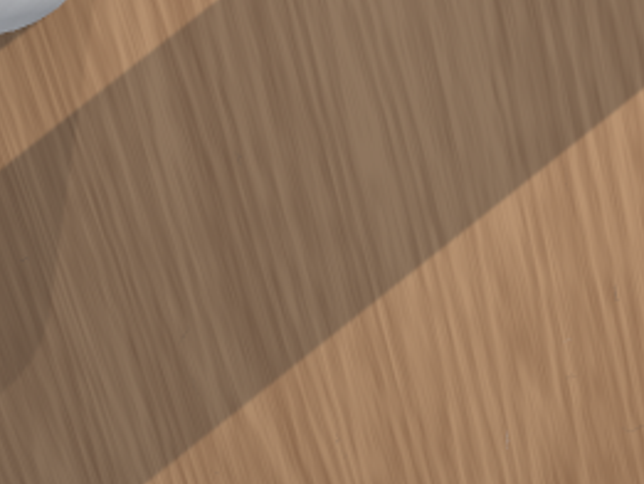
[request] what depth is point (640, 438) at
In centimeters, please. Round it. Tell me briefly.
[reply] 33 cm or so.
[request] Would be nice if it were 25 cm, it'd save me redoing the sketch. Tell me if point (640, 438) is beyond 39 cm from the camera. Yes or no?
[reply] no
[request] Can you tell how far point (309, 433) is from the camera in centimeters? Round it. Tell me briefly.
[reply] That's 32 cm.
